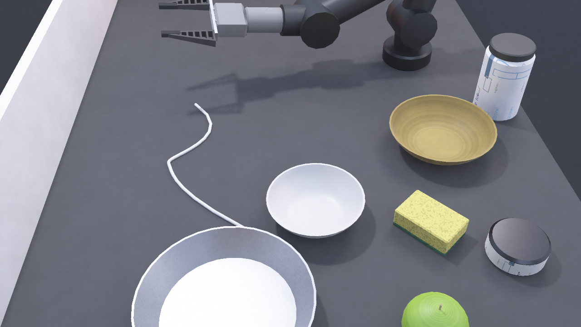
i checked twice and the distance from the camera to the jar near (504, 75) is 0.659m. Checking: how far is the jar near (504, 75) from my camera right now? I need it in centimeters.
65.9 cm
